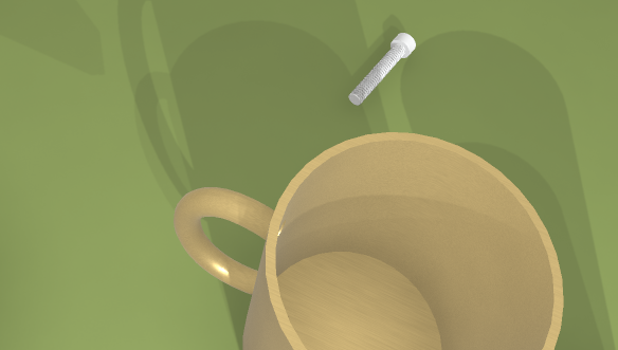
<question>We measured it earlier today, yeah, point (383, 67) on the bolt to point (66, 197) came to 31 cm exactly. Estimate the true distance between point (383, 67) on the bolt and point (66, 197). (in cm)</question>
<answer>31 centimetres.</answer>
